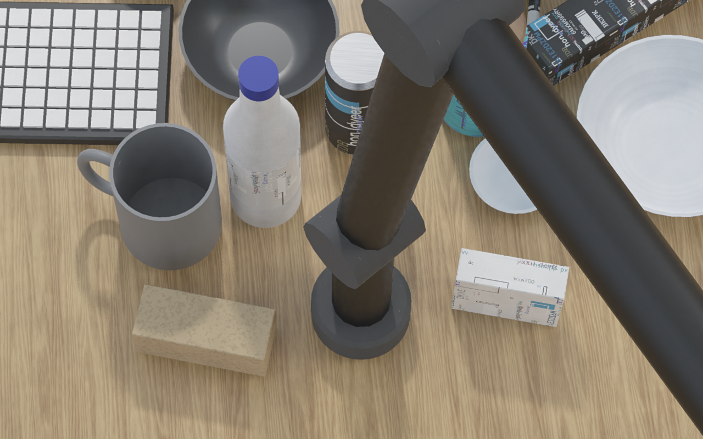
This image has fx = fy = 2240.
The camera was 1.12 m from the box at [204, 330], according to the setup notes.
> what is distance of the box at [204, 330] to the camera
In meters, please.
1.12
